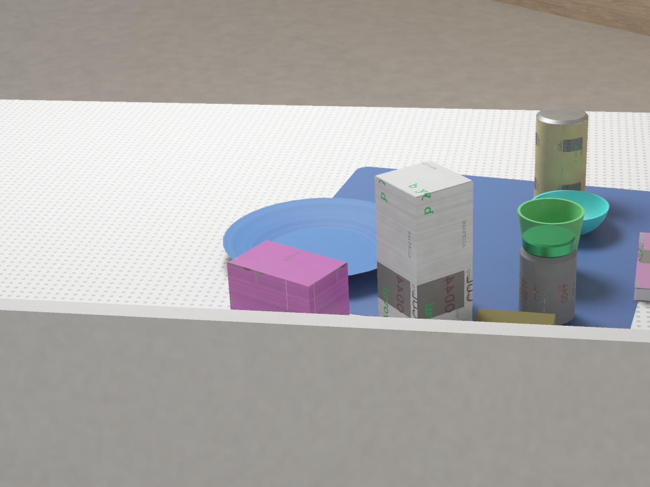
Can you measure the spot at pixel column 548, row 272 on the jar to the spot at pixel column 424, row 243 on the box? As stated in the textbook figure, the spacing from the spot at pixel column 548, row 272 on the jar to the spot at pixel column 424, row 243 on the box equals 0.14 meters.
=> 0.14 meters
